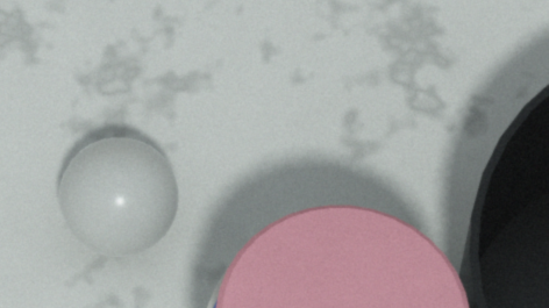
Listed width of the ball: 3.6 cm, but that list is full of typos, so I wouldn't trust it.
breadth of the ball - 4.2 cm
